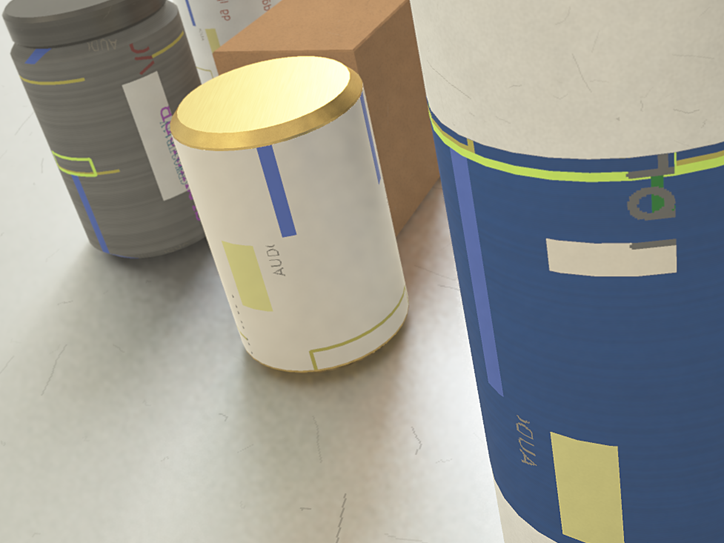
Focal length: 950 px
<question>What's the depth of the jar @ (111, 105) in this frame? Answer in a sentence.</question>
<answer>The depth is 44.6 centimeters.</answer>
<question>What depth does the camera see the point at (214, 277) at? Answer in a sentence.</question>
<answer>The point at (214, 277) sits about 46.8 centimeters away.</answer>
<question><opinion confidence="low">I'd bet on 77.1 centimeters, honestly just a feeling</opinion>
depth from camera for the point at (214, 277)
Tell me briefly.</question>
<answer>Estimated at 46.8 centimeters.</answer>
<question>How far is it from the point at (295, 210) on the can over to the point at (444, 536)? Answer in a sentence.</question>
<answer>I'd say 12.5 centimeters.</answer>
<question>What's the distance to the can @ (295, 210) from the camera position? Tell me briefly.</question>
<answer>34.4 centimeters.</answer>
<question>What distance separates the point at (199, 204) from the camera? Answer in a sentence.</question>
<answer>I'd estimate 36.1 centimeters.</answer>
